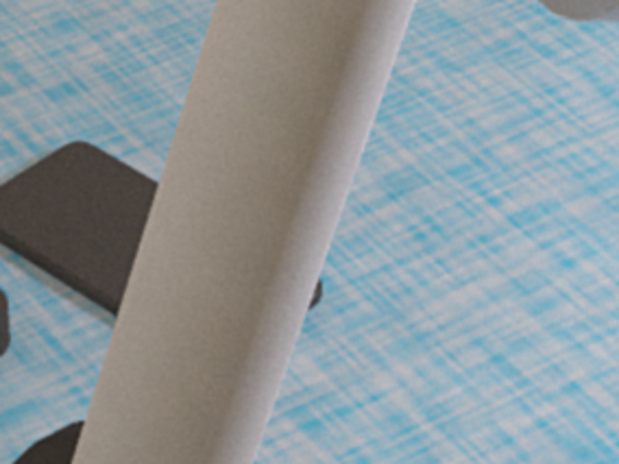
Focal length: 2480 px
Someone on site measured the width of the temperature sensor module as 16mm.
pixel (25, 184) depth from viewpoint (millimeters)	1108
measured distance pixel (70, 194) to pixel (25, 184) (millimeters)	22
